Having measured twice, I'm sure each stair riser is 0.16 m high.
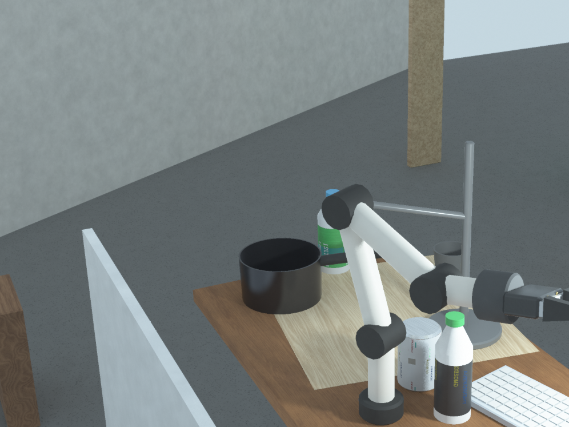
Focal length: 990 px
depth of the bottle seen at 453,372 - 1.58 m
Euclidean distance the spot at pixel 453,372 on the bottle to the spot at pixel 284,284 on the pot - 0.48 m
